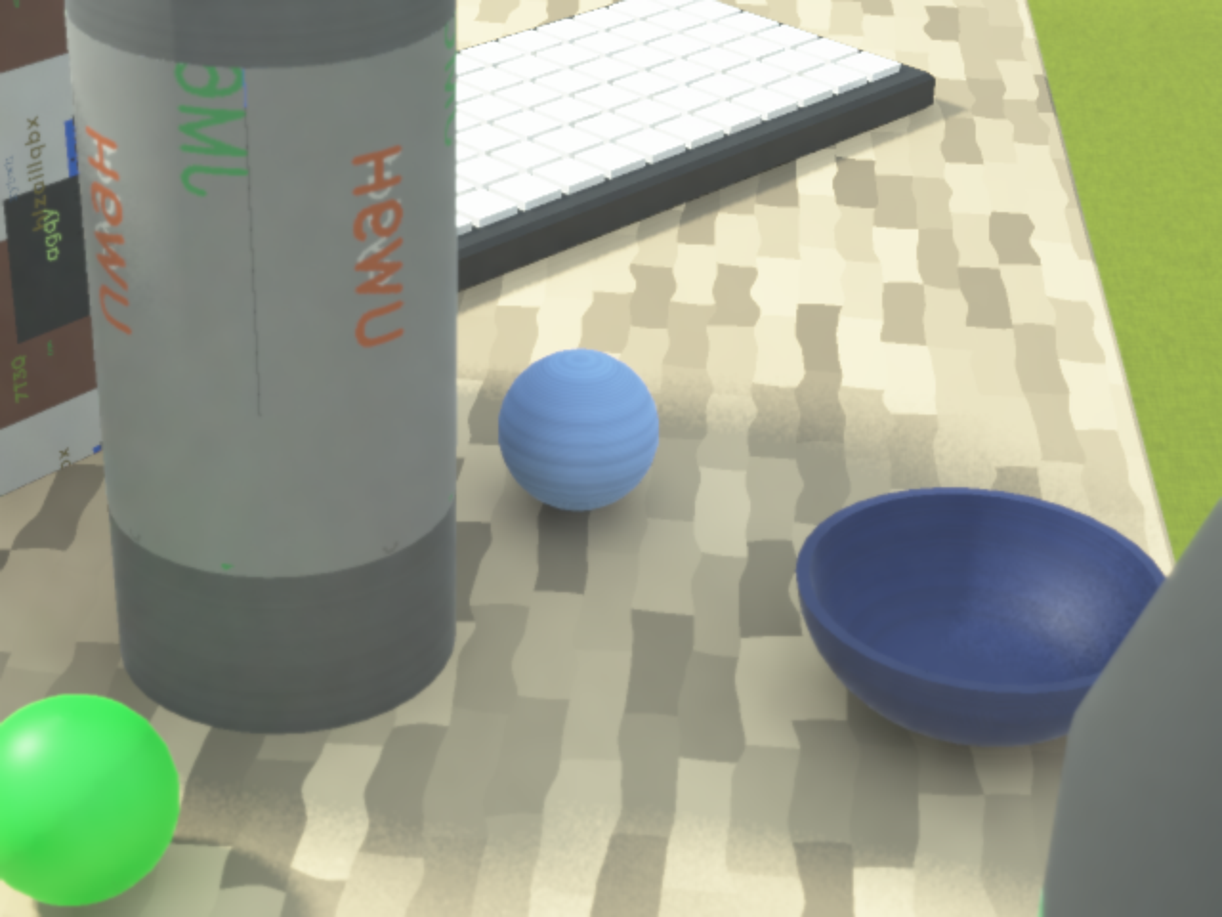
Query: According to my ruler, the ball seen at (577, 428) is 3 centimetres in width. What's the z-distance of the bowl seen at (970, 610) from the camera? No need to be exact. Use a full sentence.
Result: The z-distance from the camera to the bowl seen at (970, 610) is 41 centimetres.
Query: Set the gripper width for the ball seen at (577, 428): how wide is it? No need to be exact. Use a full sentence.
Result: For the ball seen at (577, 428), the width is 3 centimetres.
